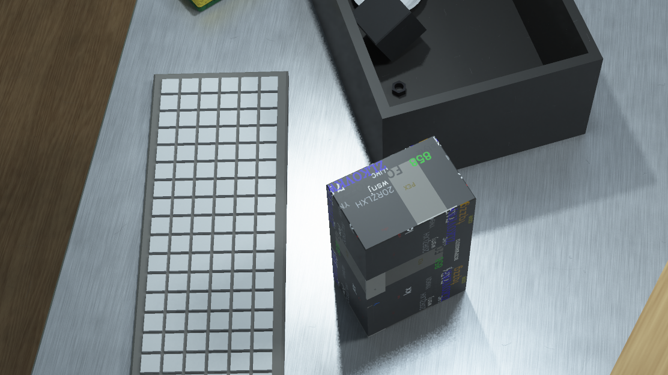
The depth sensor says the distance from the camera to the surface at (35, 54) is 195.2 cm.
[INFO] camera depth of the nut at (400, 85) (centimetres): 110.3
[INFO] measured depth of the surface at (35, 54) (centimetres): 195.2
